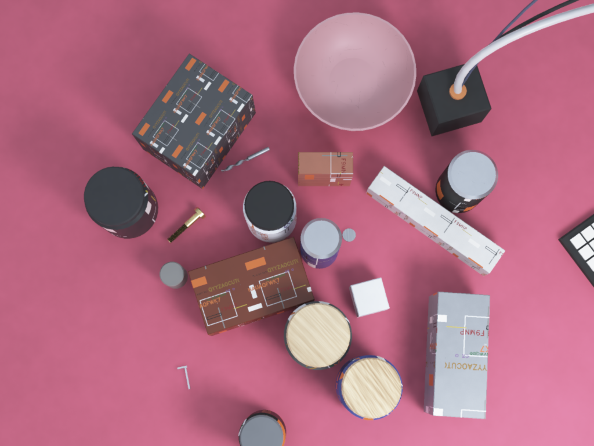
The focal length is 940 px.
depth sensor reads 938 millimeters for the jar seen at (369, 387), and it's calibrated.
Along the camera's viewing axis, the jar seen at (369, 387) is 938 millimeters out.
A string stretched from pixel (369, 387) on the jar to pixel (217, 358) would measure 190 millimeters.
